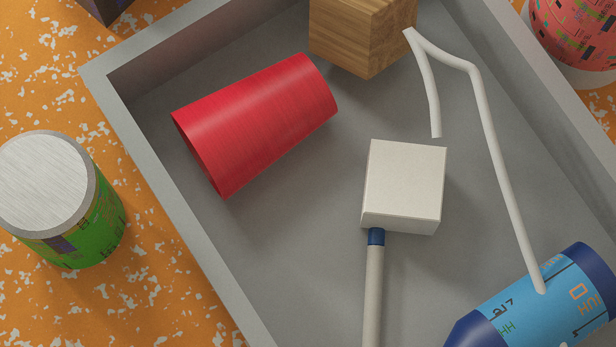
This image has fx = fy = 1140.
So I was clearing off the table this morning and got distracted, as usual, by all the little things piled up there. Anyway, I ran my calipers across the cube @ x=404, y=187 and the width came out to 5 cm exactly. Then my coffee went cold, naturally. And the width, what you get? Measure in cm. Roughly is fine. 5 cm
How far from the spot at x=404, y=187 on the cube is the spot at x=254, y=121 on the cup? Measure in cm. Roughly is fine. 10 cm
